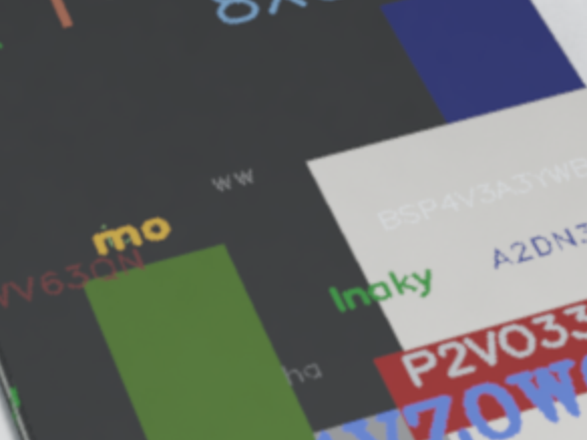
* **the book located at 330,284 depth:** 466 mm
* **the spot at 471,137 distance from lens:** 492 mm
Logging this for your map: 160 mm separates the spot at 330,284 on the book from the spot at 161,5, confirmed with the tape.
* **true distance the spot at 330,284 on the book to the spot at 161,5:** 160 mm
